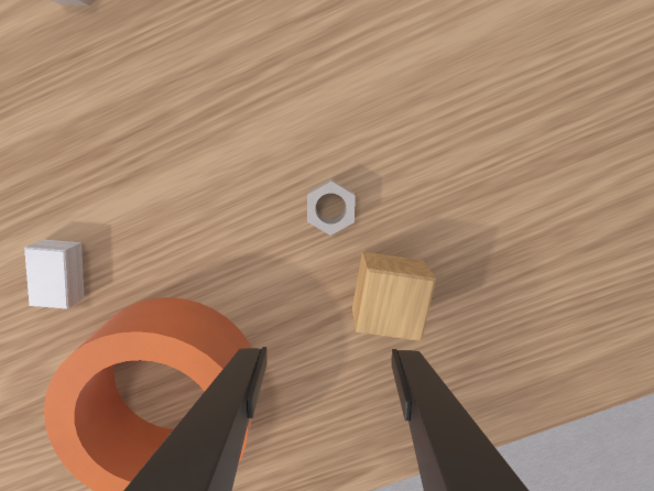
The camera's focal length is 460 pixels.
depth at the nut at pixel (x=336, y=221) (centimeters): 25.4
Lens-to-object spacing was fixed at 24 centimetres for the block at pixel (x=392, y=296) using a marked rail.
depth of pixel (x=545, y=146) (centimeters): 25.7
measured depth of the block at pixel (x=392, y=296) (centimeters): 24
